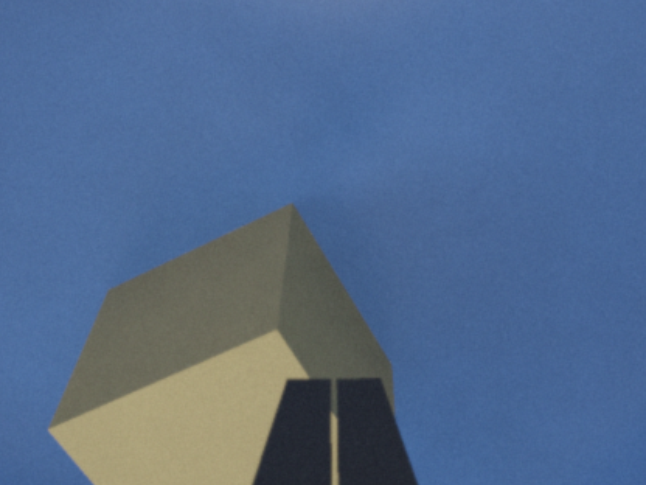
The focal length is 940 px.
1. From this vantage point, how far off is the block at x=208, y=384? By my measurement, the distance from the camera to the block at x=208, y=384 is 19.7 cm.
19.7 cm.
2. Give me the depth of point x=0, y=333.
26.2 cm.
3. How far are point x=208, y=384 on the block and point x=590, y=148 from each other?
10.9 cm.
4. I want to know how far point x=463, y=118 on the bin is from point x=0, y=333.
14 cm.
